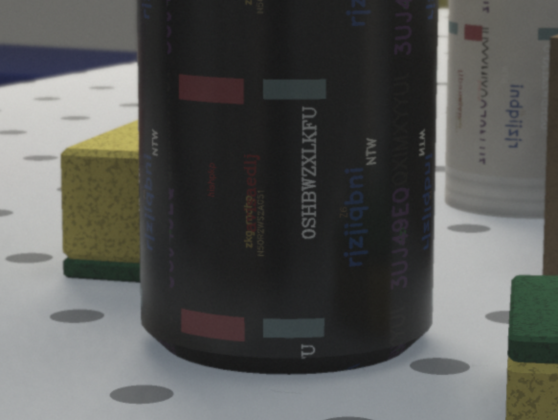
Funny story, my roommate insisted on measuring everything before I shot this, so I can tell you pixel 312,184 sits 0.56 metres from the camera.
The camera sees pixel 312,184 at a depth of 0.56 metres.
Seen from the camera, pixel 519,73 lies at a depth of 0.827 metres.
